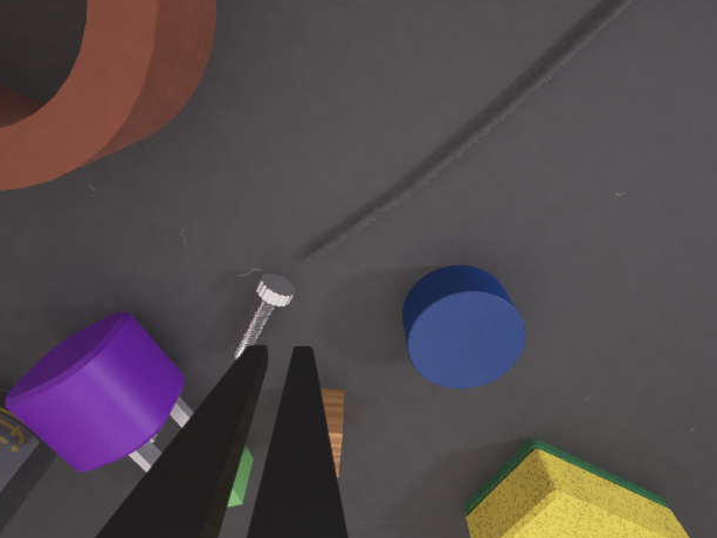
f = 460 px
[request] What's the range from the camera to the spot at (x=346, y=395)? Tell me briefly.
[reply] Looks like 8.3 inches.
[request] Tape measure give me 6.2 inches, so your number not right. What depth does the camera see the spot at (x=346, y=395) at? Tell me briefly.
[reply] That's 6.2 inches.
